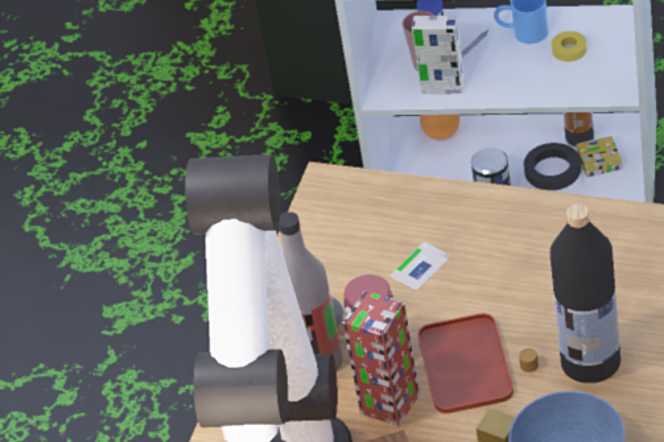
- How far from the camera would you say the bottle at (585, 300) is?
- 3.52 m
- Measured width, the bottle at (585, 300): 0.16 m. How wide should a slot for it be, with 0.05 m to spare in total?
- 0.21 m
